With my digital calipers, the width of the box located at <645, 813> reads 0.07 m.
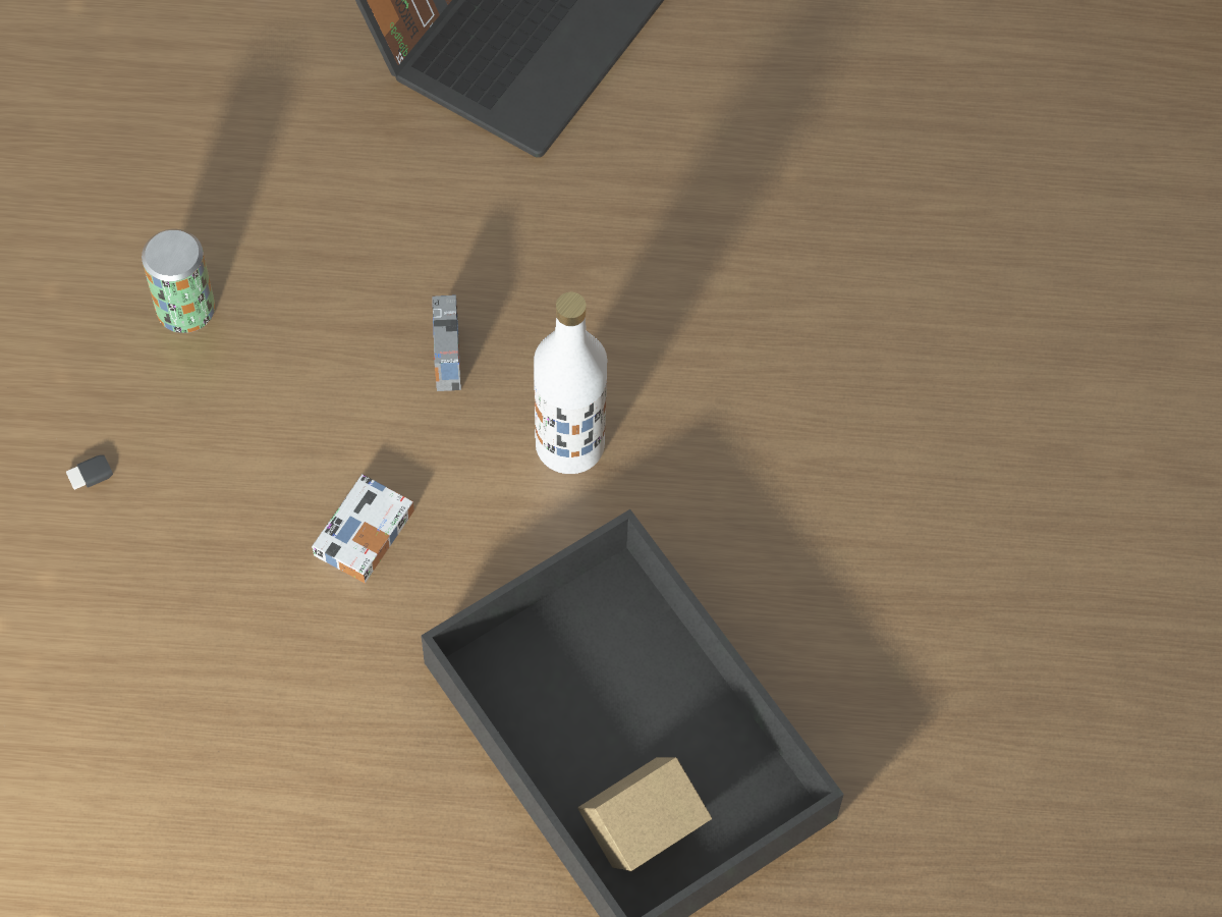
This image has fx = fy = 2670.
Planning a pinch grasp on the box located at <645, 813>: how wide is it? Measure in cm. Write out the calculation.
Actual size = 7.0 cm (your figure)
So the width is 7.0 cm.
